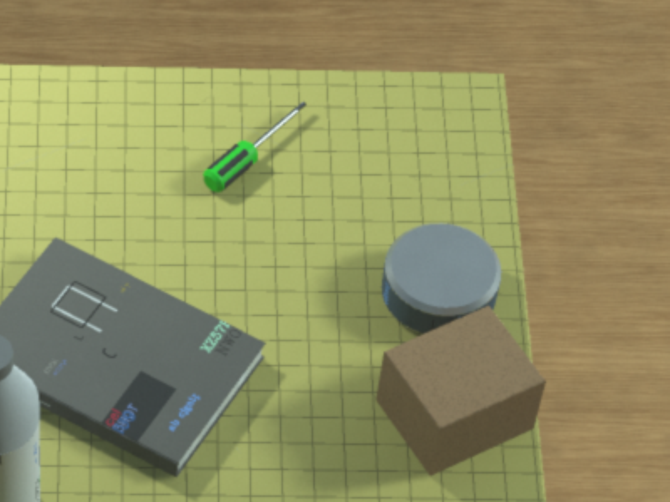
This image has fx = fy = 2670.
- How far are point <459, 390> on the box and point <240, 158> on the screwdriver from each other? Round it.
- Around 0.3 m
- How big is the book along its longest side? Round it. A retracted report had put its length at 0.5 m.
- Around 0.2 m
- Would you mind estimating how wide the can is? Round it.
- Around 0.1 m
